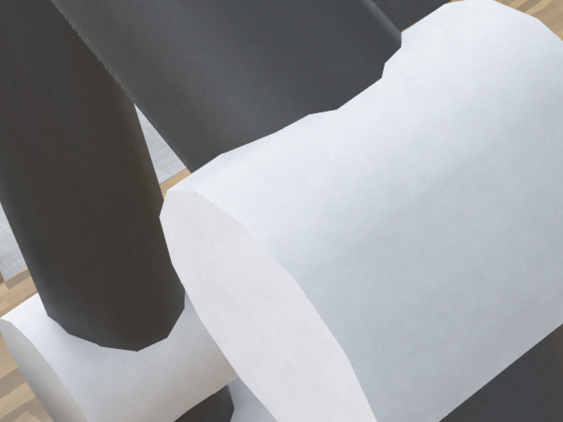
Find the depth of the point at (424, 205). 41.5cm
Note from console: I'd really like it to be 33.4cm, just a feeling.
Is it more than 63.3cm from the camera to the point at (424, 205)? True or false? false
